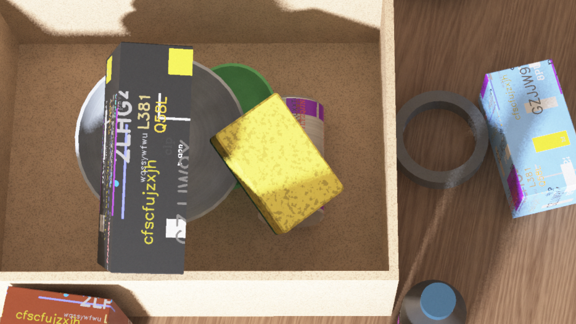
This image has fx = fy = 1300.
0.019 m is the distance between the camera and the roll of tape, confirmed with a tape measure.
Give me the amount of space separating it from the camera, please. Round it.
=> That 0.019 m doesn't fit this picture. I'd estimate 1.3 m.
